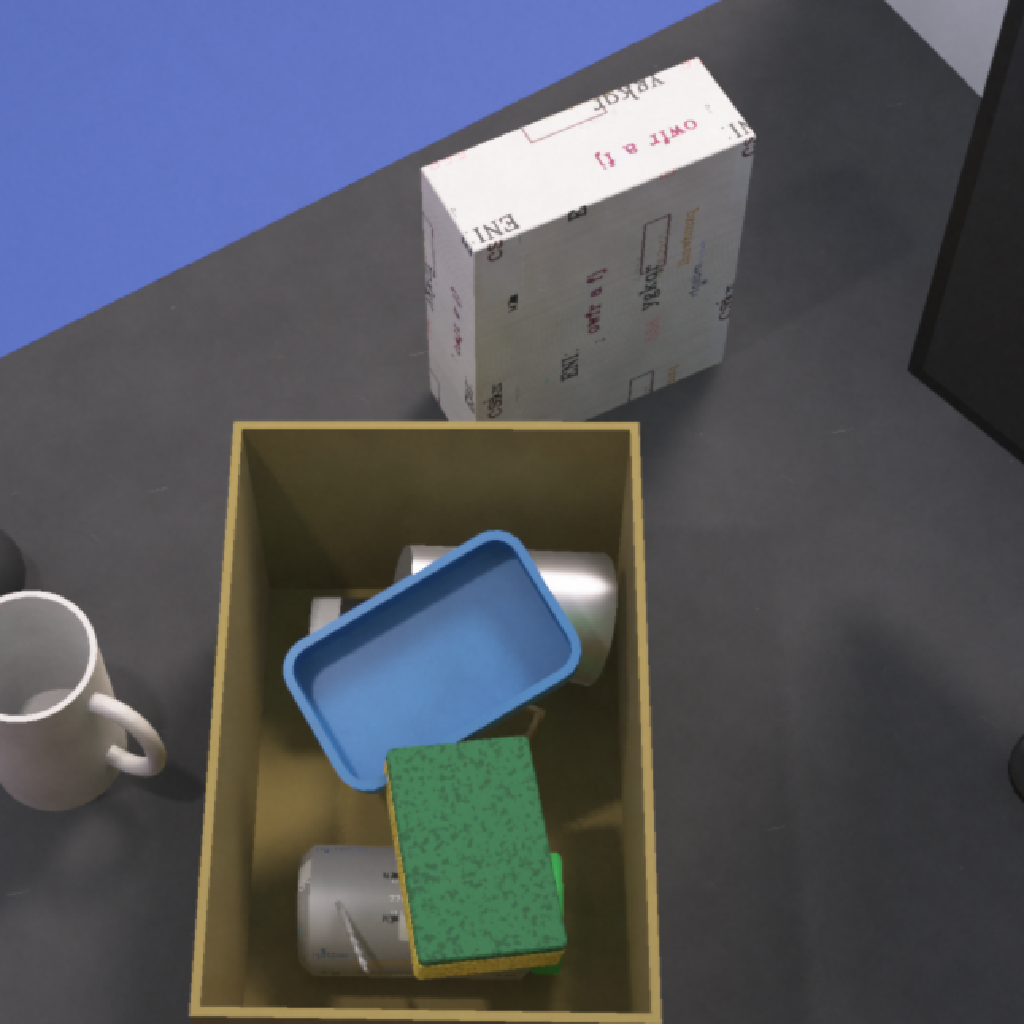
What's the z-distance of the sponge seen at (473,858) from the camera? Looks like 104.5cm.
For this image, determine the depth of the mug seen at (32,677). It's roughly 122.1cm from the lens.
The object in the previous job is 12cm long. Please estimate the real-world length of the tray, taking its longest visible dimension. close to 13.3cm
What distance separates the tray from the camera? Roughly 111.2cm from the viewpoint.
